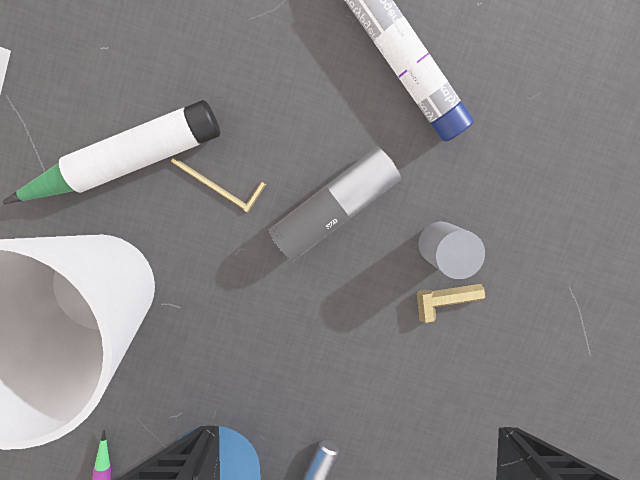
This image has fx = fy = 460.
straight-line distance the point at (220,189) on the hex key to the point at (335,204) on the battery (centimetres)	6.2
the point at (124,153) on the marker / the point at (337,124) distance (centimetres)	10.6
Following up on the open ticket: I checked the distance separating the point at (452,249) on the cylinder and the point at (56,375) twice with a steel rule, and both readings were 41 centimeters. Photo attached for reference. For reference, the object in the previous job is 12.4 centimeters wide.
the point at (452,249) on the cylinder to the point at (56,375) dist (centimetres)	41
